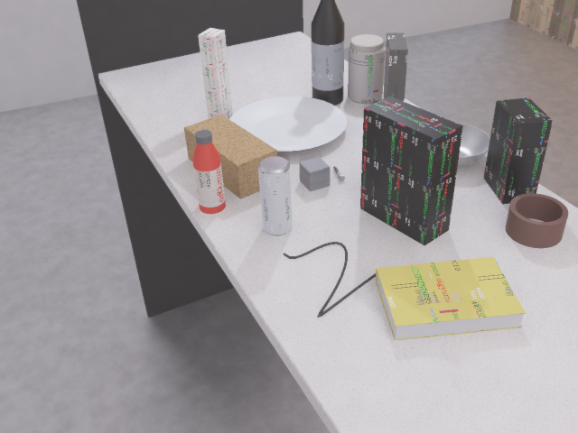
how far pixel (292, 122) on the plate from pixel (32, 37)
~261.1 cm
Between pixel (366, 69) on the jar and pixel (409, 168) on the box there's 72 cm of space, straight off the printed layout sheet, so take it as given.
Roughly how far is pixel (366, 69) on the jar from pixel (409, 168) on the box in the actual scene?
72 cm
